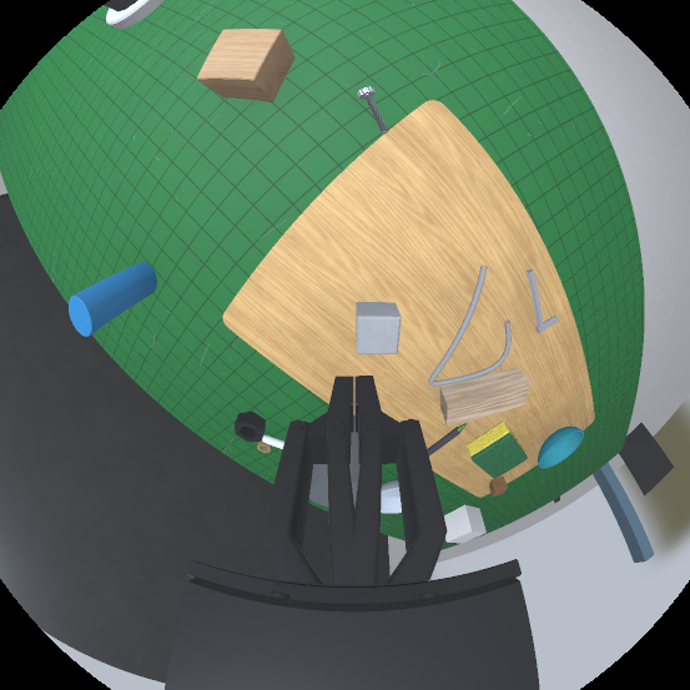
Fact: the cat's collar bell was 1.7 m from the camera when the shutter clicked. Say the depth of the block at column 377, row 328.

About 0.178 m

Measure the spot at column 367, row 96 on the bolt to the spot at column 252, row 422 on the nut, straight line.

About 0.307 m

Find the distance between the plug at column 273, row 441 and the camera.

About 0.281 m

